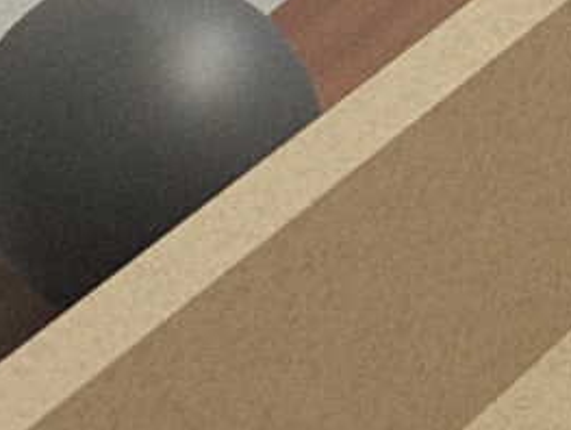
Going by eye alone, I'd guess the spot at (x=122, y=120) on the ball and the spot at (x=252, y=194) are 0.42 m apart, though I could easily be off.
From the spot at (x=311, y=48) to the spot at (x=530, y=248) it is 0.1 m.
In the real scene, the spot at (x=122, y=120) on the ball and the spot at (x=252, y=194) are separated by 0.05 m, point to point.
